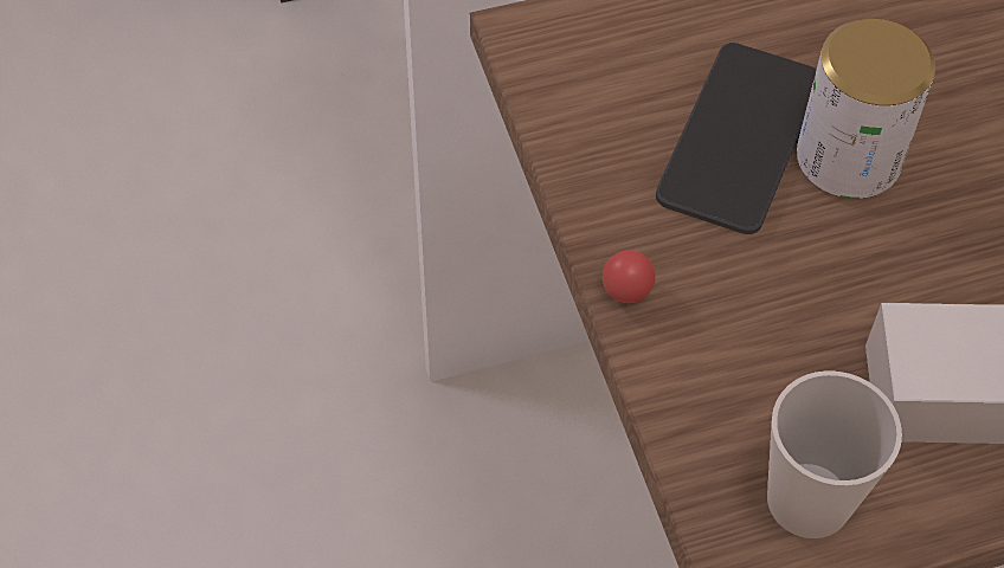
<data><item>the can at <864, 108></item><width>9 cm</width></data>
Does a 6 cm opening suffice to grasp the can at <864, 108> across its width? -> Nope
